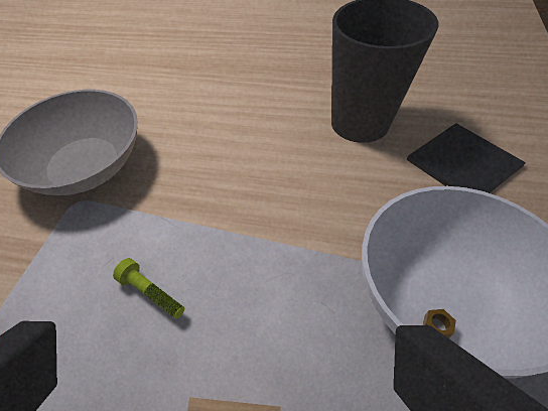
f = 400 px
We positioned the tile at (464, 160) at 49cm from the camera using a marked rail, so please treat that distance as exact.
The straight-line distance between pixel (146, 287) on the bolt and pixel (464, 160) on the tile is 38.5cm.
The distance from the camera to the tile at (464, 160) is 49cm.
